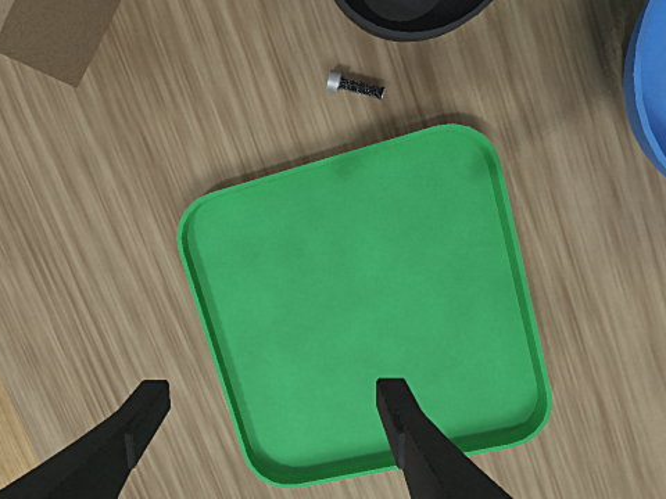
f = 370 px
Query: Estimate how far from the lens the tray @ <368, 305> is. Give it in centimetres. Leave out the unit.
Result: 25.1
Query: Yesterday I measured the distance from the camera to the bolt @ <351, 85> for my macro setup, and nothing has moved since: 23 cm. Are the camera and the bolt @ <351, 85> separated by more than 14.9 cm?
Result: yes
